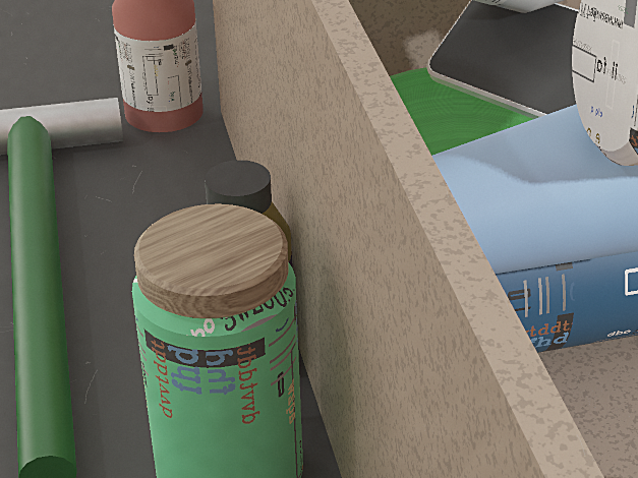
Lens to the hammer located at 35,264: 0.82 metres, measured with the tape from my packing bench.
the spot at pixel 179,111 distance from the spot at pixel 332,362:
0.348 metres
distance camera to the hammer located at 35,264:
0.82 metres
